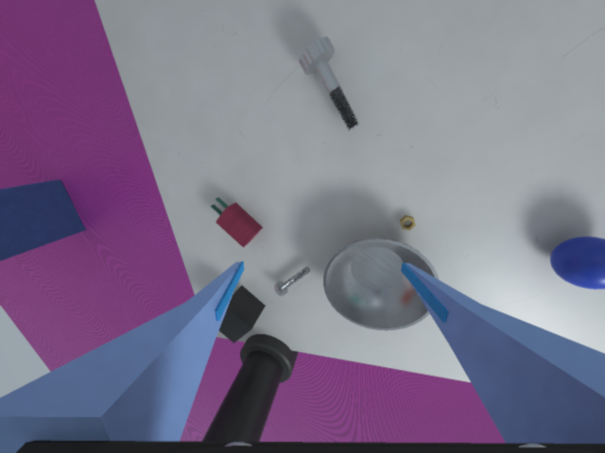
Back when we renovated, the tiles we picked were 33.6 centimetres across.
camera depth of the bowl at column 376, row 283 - 26.6 centimetres
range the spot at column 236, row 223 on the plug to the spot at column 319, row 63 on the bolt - 17.4 centimetres
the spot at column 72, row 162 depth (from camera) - 157.4 centimetres
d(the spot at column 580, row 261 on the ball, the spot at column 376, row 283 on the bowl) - 16.2 centimetres
